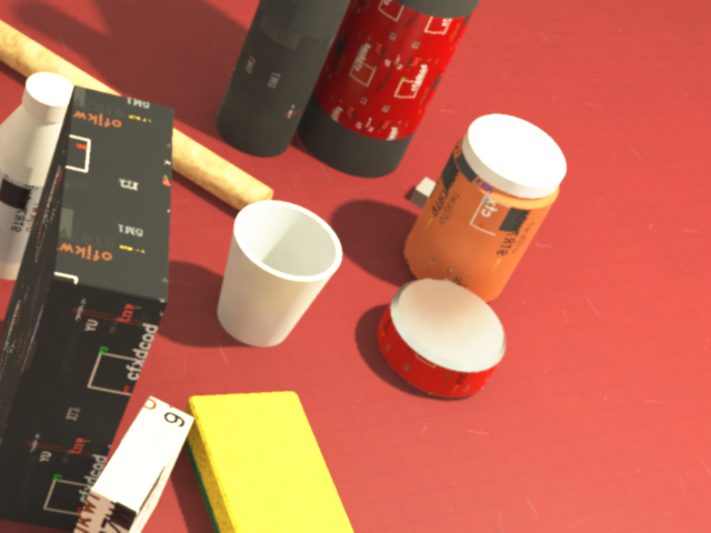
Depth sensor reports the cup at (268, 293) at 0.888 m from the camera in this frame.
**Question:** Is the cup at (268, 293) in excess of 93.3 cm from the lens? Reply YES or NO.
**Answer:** NO.

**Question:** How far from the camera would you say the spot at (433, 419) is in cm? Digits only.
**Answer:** 93.5

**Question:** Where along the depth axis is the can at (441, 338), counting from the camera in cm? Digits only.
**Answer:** 94.1

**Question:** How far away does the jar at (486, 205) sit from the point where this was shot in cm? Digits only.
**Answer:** 95.9

